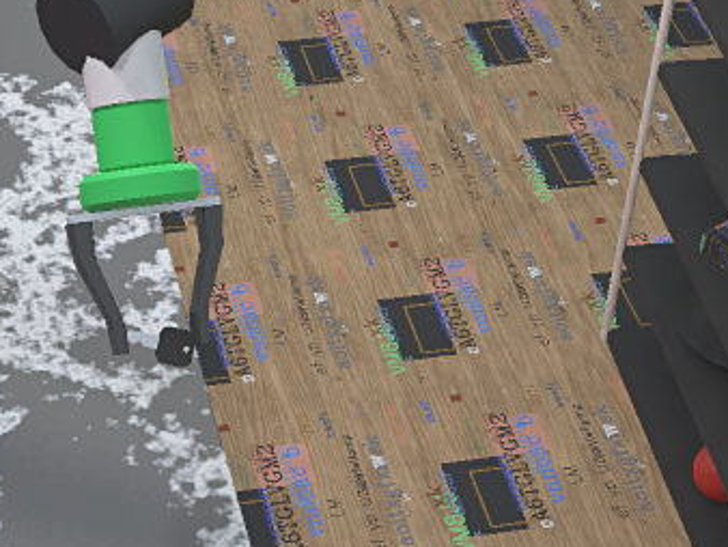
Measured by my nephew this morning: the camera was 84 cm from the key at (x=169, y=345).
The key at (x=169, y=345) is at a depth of 84 cm.
